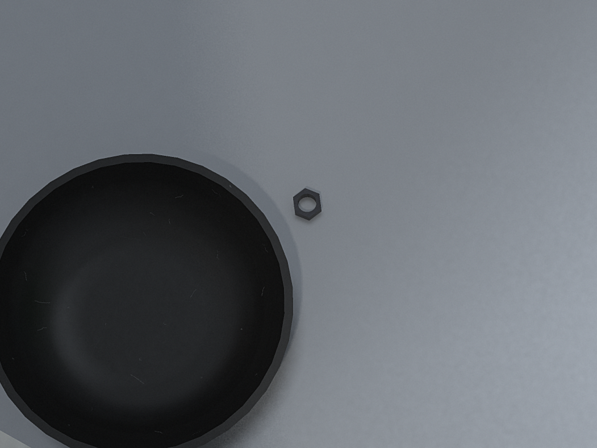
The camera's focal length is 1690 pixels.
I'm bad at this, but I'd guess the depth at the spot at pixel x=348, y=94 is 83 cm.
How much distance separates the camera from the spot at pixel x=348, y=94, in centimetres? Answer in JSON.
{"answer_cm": 62}
